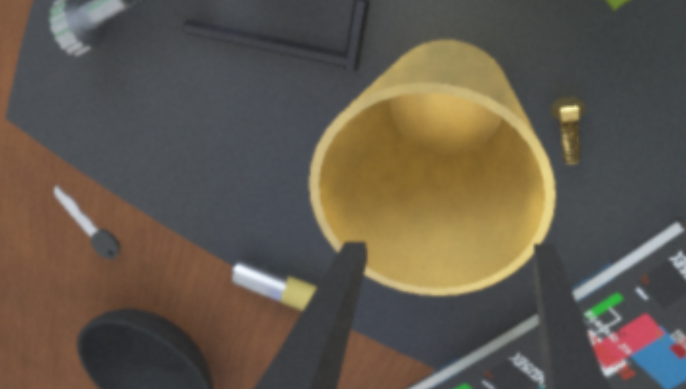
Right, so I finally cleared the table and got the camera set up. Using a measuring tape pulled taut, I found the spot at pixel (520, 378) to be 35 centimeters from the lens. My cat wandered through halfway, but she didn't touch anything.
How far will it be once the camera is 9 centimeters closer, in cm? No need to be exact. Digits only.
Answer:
26
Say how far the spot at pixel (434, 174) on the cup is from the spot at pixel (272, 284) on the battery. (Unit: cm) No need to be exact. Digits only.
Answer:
12
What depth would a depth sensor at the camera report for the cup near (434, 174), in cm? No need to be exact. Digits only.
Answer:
28
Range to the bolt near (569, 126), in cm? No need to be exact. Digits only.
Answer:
27
